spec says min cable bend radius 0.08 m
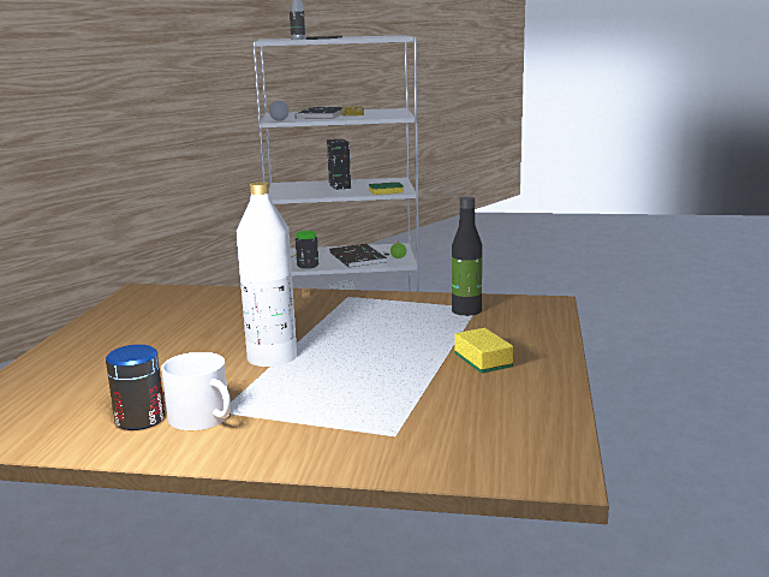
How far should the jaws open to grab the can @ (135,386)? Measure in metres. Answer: approx. 0.072 m
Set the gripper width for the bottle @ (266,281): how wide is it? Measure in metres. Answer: approx. 0.084 m
